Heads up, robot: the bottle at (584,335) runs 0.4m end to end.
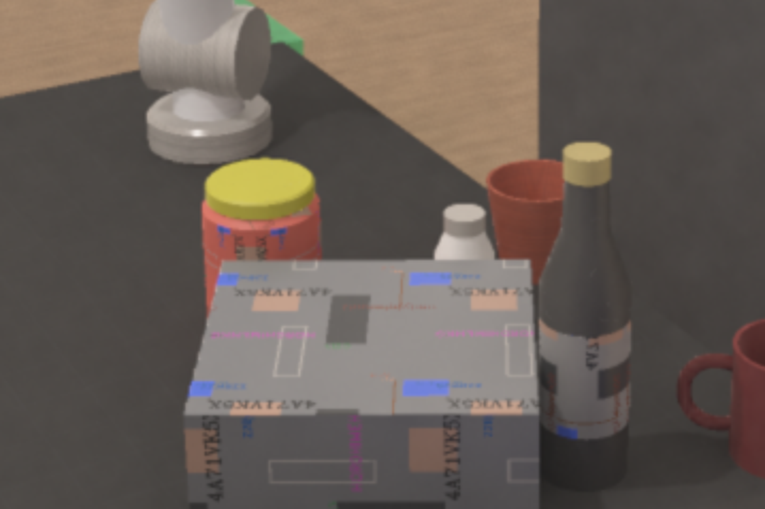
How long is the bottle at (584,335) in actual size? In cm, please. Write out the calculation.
Actual size = 40.0 cm (as stated)
No estimate is needed, so the answer is 40.0 cm.
